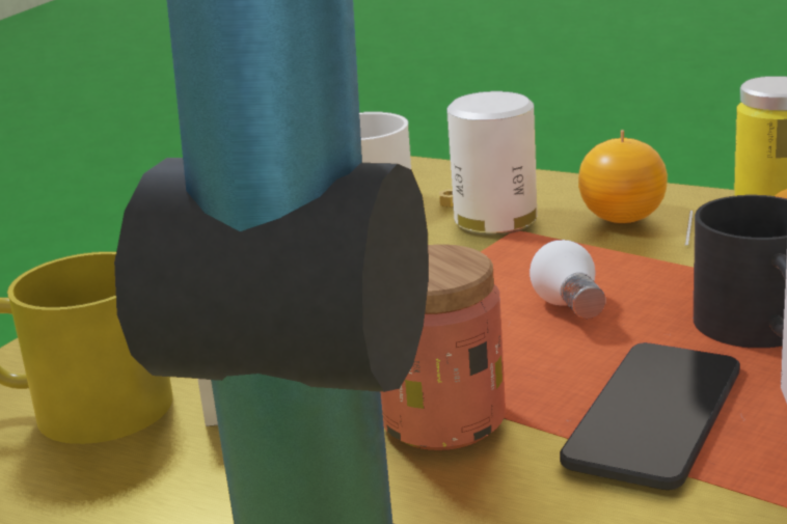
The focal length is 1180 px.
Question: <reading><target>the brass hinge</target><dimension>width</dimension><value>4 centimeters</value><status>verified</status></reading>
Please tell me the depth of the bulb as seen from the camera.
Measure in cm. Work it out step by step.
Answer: True span ≈ 4.6 cm
Edge pixels: (558, 304), (584, 249)
Span in the image = √((584 − 558)² + (304 − 249)²) = 61 px
Depth = focal length × true span / span in the image = 1180 × 4.6 / 61 = 89.0 cm
